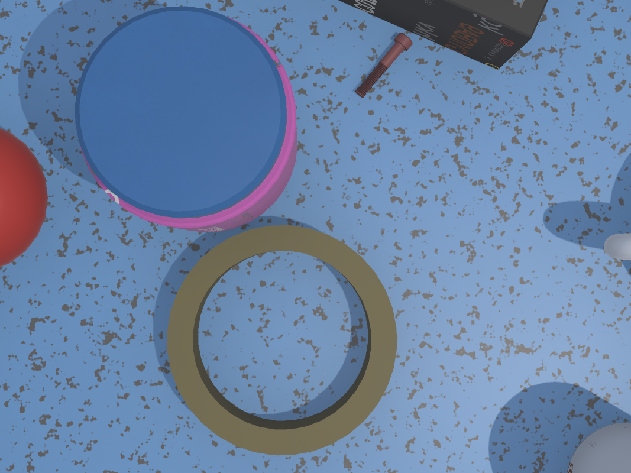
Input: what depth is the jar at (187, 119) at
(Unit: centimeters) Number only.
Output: 36.6
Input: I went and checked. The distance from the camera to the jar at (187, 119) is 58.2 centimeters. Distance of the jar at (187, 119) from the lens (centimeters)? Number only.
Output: 58.2
